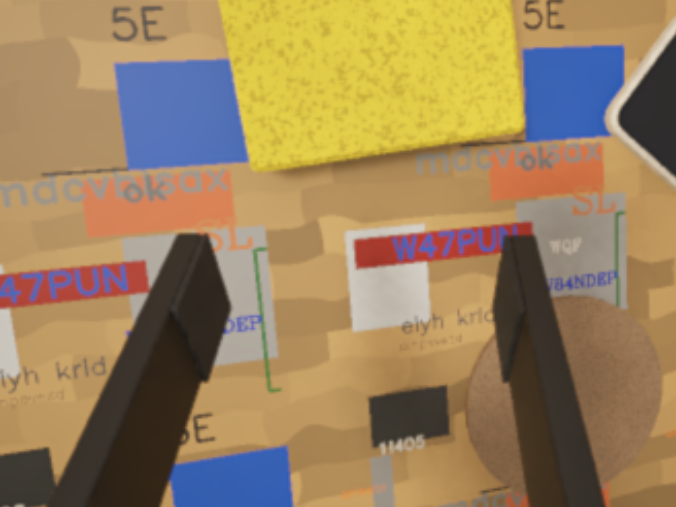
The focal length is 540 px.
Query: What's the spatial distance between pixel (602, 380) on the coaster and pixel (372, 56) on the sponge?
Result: 18.6 centimeters
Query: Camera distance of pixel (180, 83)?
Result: 21.6 centimeters
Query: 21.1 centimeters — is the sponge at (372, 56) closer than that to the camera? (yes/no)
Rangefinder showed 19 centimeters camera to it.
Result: yes
